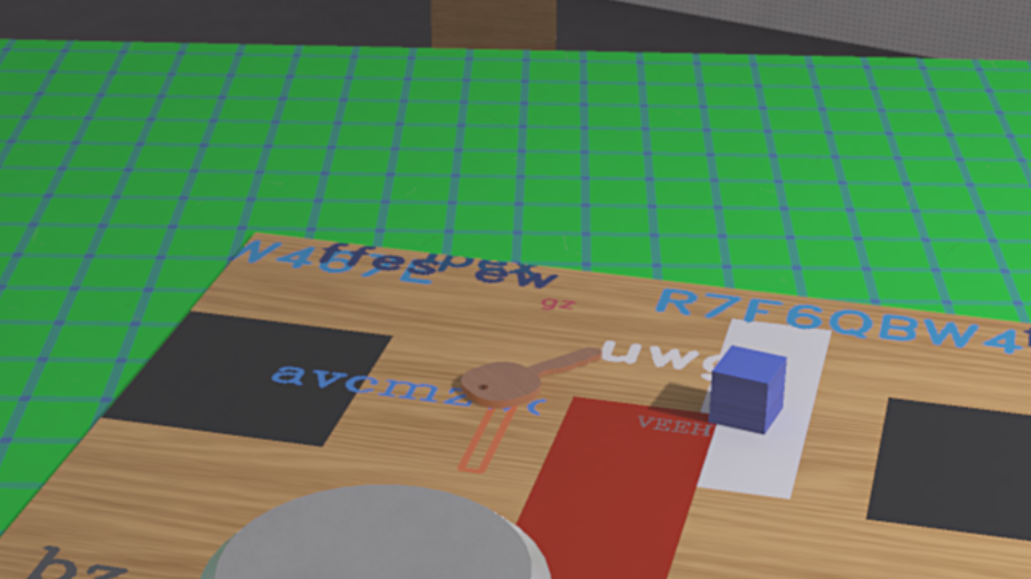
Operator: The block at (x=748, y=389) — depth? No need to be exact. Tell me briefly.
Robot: 68 centimetres or so.
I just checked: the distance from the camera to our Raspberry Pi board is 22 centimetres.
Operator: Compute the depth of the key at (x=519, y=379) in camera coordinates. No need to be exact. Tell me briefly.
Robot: The key at (x=519, y=379) sits about 71 centimetres away.
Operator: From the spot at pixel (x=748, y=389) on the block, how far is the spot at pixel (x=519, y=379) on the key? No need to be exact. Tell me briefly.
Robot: Just about 8 centimetres.
